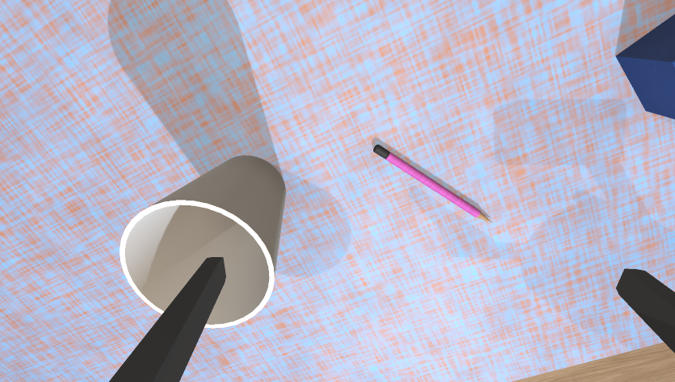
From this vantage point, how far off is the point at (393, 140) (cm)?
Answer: 29.1 cm
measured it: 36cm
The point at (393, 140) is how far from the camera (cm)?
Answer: 36 cm
